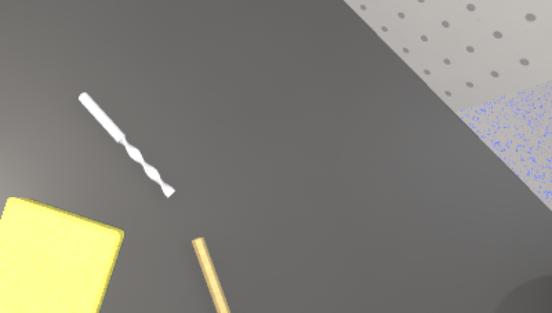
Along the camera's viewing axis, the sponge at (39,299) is 0.18 metres out.
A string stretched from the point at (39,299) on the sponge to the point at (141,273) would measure 0.06 metres.
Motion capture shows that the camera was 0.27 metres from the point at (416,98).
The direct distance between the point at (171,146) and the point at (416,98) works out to 0.14 metres.
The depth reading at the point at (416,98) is 0.27 metres.
